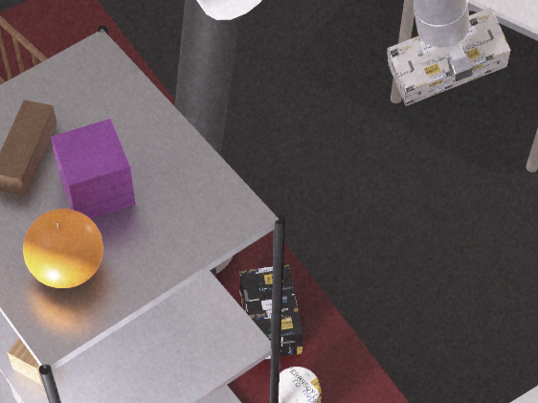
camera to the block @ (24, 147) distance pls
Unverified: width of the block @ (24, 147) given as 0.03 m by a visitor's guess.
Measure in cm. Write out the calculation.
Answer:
Actual size ≈ 4.3 cm
Opposite edges: (6, 139), (42, 155)
Size in pixels = √((42 - 6)² + (155 - 139)²) = 39 px
Focal length ≈ 1240 px
Depth = focal length · actual size / size in pixels = 1240 · 4.3 / 39 = 136.7 cm
